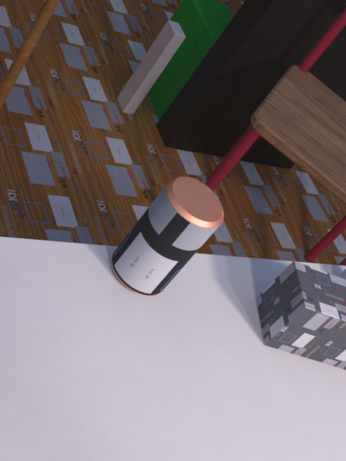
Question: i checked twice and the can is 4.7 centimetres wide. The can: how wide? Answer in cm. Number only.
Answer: 4.7

